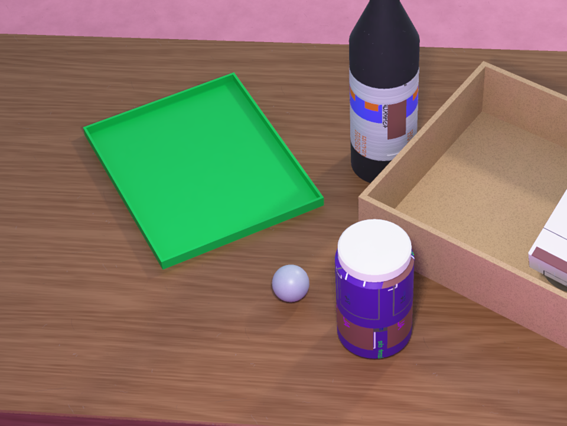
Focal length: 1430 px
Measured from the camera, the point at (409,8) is 3.01 m away.
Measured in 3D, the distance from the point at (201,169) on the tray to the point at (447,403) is 0.43 m.
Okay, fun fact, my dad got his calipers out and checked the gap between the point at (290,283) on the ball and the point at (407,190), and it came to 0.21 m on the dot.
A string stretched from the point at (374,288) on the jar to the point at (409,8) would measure 1.76 m.
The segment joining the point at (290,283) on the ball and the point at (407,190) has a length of 0.21 m.
